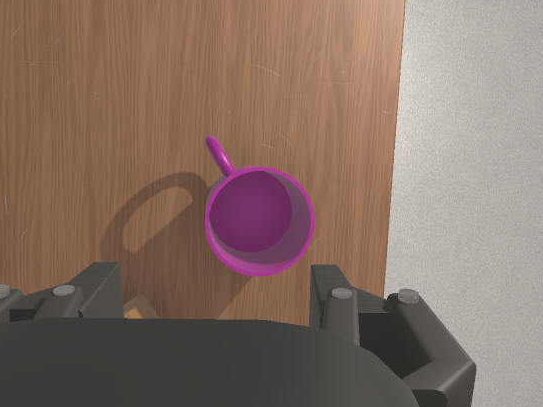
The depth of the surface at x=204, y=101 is 18.2 inches.
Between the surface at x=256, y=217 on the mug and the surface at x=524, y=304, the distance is 47.7 inches.
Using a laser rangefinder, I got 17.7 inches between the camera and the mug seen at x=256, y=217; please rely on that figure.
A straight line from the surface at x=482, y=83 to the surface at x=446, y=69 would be 4.1 inches long.
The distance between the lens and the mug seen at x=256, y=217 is 17.7 inches.
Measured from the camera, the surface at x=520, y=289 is 51.9 inches away.
